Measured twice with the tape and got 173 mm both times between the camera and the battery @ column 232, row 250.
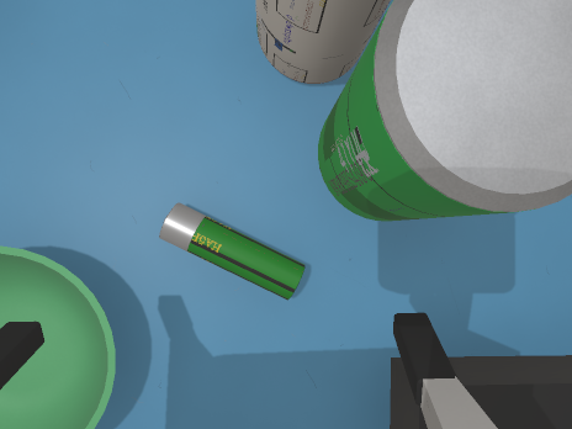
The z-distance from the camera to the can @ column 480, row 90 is 88 mm.
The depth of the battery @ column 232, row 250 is 173 mm.
